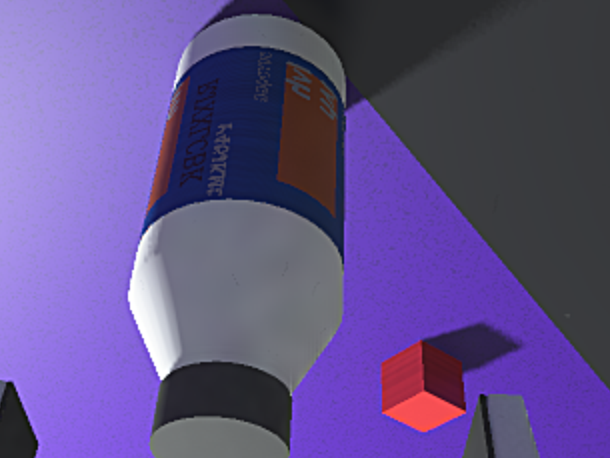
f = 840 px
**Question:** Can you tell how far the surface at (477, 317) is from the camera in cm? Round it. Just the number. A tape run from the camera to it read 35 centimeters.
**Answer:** 35

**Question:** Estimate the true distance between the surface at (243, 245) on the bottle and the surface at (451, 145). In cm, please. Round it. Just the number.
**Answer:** 11

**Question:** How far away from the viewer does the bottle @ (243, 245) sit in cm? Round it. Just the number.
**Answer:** 19

